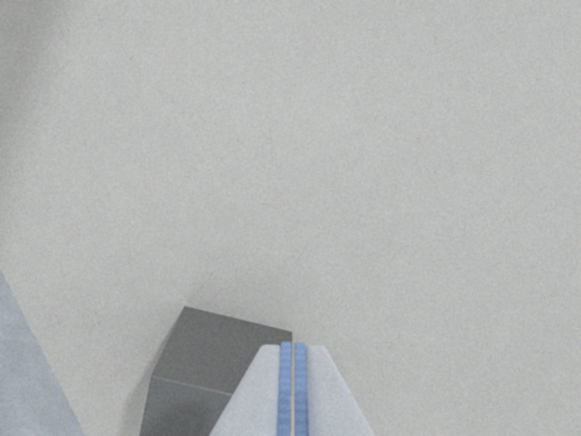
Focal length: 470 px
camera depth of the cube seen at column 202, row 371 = 7.8 in
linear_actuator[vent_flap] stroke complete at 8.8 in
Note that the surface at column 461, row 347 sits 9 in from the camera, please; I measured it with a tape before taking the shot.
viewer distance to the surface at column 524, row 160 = 7.8 in
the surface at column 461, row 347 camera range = 9 in
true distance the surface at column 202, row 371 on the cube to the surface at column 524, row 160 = 6.3 in
